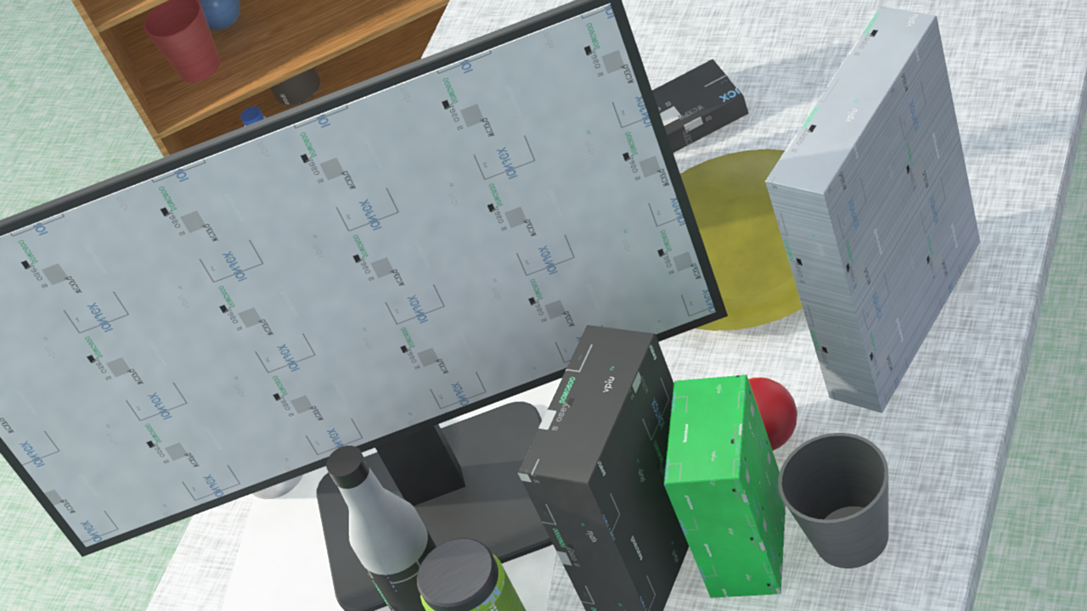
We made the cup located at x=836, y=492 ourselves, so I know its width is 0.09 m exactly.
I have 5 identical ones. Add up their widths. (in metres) 0.45
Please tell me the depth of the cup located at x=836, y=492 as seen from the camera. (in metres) 1.76
